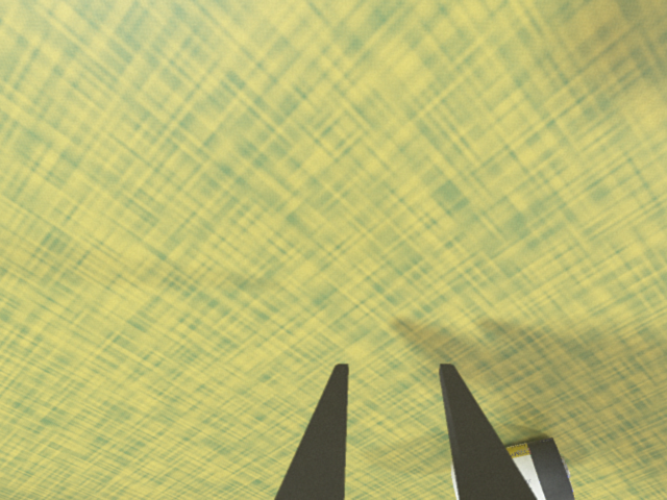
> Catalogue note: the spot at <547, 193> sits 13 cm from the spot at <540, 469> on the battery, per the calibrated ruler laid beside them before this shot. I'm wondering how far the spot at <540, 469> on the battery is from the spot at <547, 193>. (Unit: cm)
13 cm.
